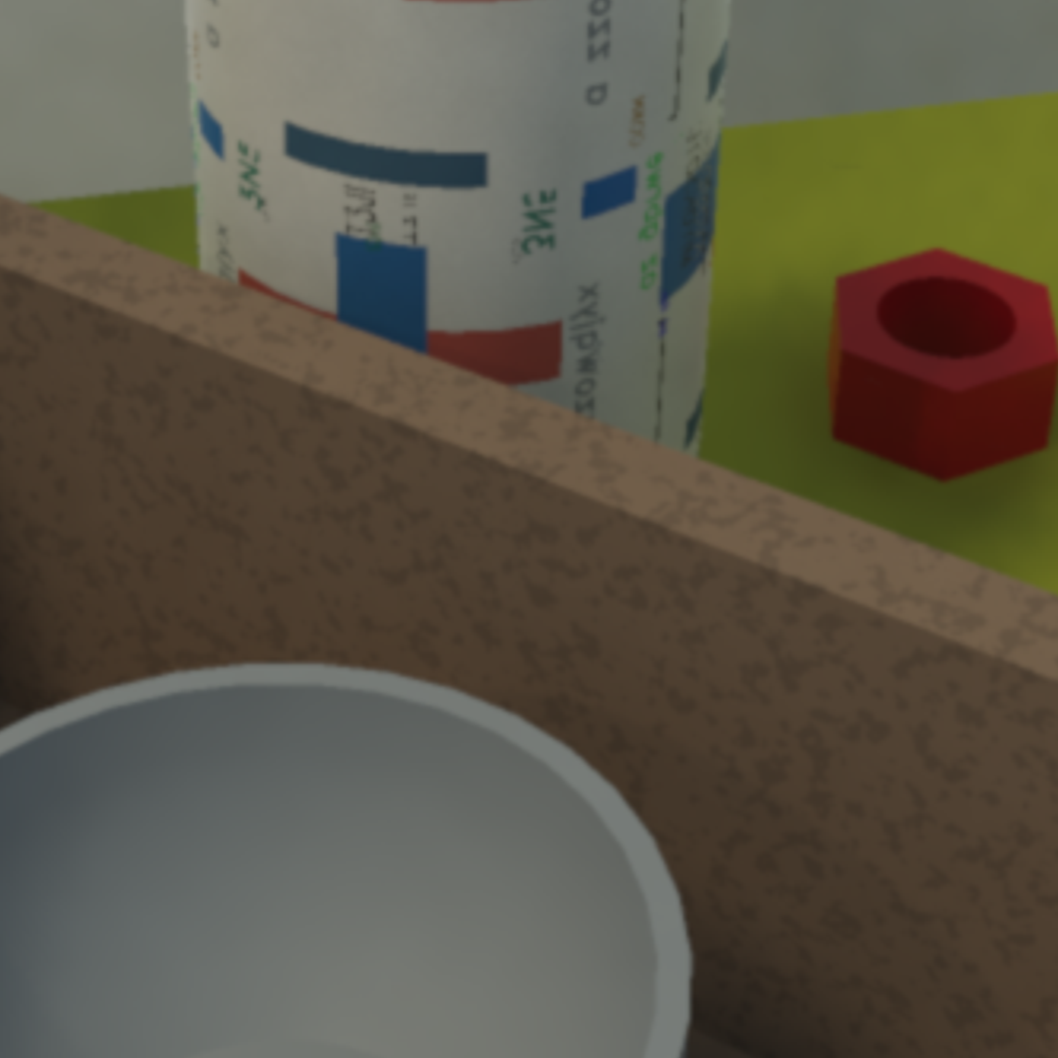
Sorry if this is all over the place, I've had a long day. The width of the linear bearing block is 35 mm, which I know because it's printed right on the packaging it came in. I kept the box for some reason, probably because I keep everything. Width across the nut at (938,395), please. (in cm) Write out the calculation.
Depth ≈ 41.4 cm
Endpoints: (831, 354), (1055, 376)
Apparent size = sqrt((1055 - 831)^2 + (376 - 354)^2) = 225 px
Focal length ≈ 2840 px
Physical size = depth * apparent size / focal length = 41.4 * 225 / 2840 = 3.3 cm
